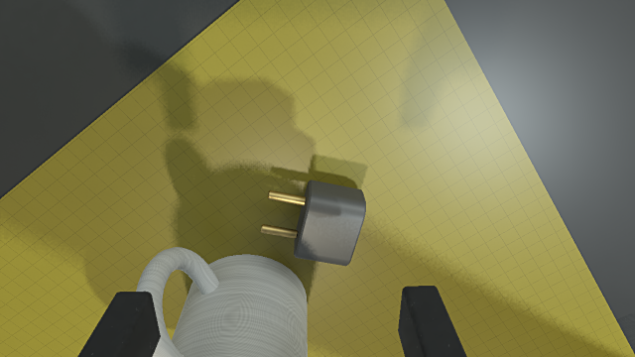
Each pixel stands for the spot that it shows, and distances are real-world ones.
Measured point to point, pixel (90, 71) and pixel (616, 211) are 0.268 m apart.
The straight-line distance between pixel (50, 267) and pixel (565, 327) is 0.299 m.
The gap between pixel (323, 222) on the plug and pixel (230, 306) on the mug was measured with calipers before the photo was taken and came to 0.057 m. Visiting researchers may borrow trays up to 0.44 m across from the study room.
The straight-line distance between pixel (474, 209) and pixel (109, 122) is 0.184 m.
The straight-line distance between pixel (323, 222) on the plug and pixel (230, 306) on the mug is 0.057 m.
